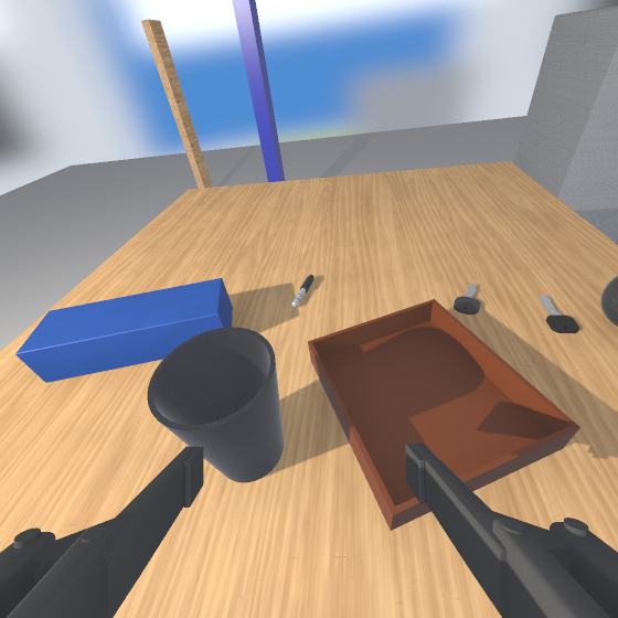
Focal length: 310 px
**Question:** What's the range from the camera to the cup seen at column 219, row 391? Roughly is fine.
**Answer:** Around 22 cm.

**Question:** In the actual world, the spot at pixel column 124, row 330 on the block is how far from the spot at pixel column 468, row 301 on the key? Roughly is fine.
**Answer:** Somewhere around 34 cm.

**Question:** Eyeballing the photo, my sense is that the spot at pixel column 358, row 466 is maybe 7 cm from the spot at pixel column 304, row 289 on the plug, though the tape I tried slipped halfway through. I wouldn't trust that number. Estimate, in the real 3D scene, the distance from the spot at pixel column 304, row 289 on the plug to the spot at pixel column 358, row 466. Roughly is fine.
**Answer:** I get 20 cm.

